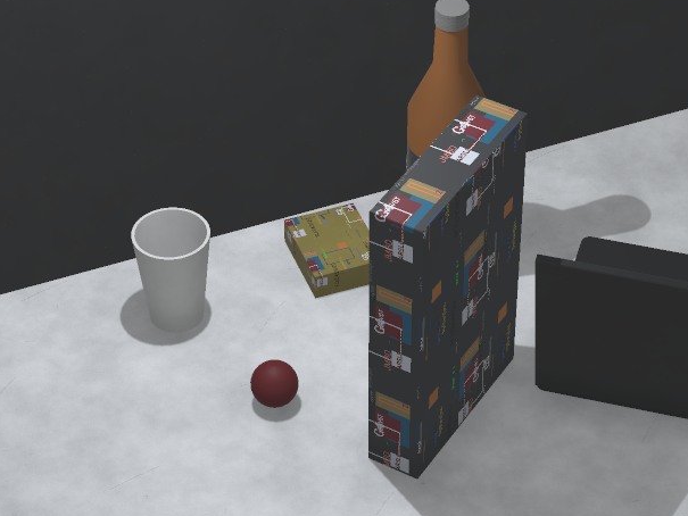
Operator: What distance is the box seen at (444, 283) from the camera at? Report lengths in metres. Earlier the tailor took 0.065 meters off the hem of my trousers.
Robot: 1.95 meters
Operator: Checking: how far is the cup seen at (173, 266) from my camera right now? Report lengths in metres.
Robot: 2.14 meters
